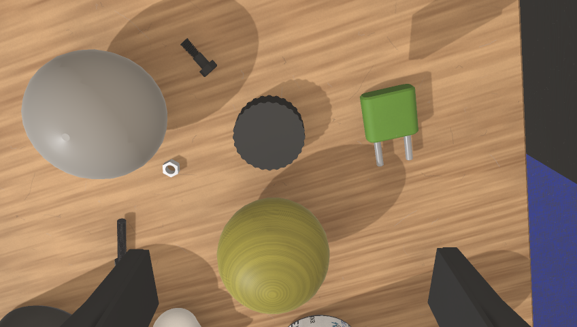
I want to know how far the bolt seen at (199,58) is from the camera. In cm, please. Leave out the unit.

20.2

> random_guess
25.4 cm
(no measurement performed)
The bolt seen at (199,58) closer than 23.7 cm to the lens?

yep

